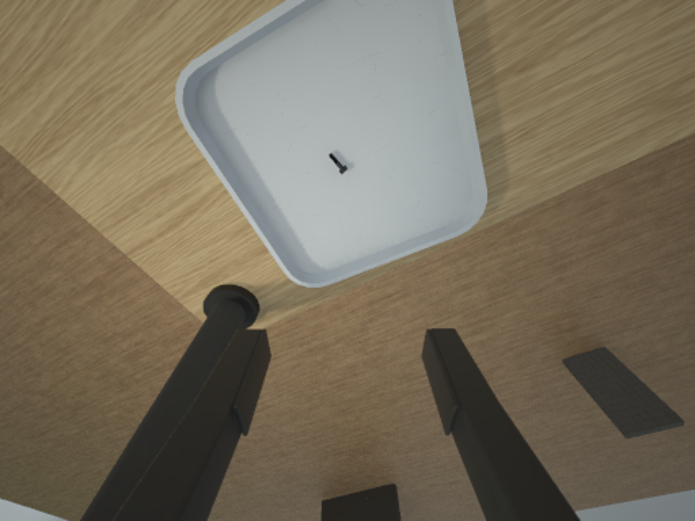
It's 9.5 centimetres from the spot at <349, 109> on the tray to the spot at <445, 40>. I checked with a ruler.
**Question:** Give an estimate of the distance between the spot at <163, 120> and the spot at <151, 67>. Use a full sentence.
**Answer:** The vector from the spot at <163, 120> to the spot at <151, 67> has a length of 4.2 centimetres.

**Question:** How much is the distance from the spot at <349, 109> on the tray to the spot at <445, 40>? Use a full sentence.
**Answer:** The direct distance between the spot at <349, 109> on the tray and the spot at <445, 40> works out to 9.5 centimetres.

